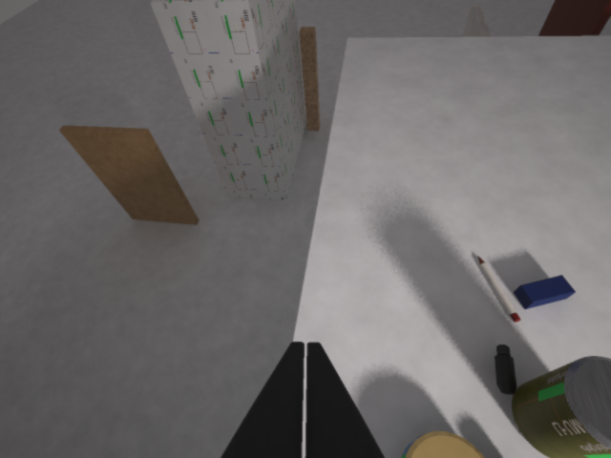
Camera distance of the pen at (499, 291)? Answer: 42.4cm
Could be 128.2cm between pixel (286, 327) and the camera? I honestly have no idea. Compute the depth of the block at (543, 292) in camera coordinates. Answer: 40.4cm
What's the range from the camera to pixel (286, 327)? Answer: 138.2cm
